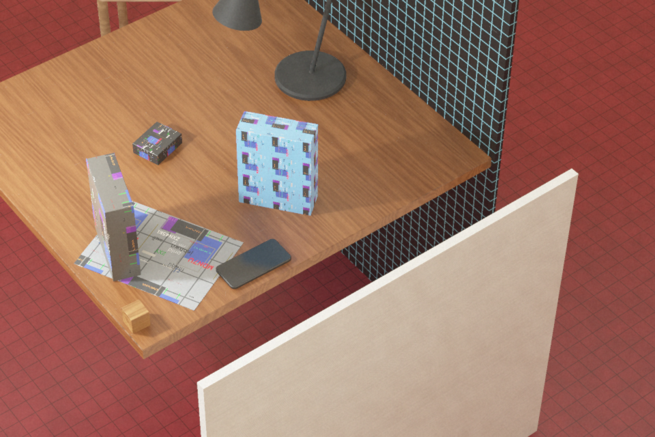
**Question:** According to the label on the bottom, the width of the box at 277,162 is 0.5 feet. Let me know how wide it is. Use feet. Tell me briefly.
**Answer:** From what you told me, 0.5 feet.

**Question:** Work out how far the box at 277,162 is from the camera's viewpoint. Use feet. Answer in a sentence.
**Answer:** That's 10.4 feet.

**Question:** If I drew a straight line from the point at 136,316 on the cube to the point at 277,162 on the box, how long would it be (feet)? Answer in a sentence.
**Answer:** I get 1.3 feet.

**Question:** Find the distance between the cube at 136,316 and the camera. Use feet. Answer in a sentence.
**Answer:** It's 9.9 feet away.

